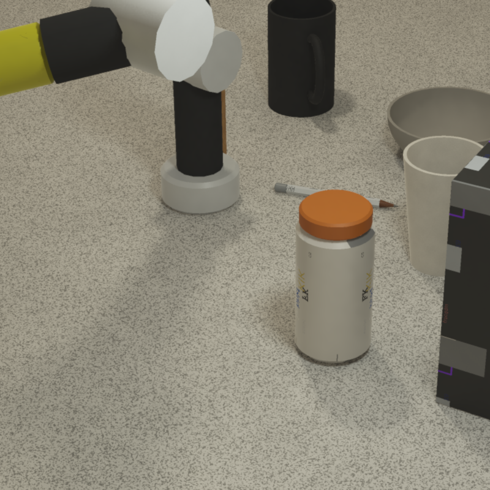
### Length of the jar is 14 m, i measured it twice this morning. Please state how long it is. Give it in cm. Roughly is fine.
It looks closer to 14 centimeters, so I'd double-check that 14 m.

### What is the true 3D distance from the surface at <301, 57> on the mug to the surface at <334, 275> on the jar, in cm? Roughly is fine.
Approx. 46 centimeters

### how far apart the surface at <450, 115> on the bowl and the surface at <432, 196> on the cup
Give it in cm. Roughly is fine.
Approx. 30 centimeters

